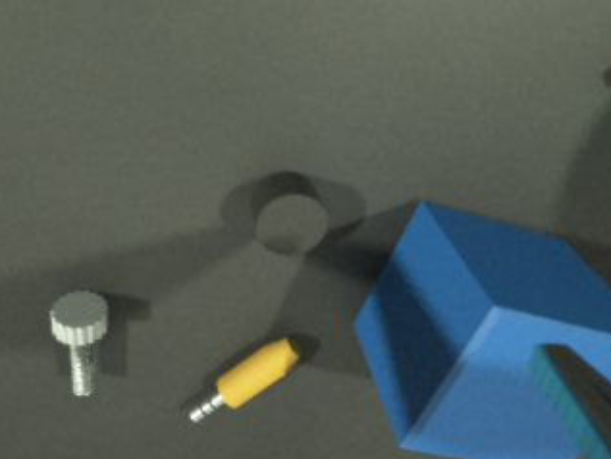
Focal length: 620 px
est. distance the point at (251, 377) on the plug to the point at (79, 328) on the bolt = 5.1 cm
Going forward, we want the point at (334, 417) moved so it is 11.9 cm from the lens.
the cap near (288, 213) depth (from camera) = 14.7 cm
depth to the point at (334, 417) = 20.7 cm
